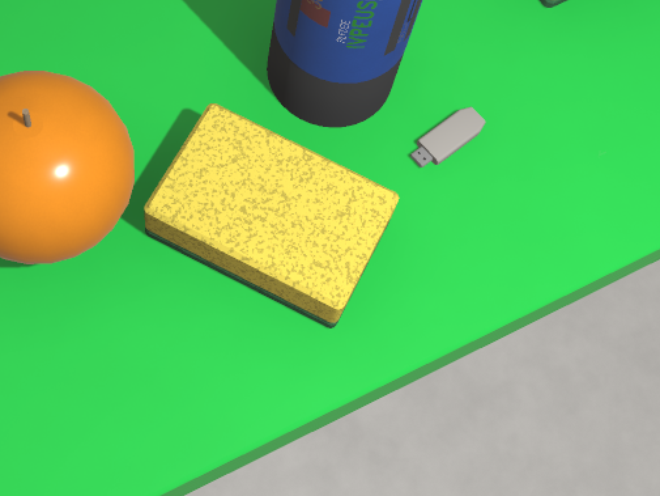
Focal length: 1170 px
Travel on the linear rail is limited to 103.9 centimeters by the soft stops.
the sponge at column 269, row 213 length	9.2 centimeters
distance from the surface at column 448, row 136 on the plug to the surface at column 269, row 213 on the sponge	10.2 centimeters
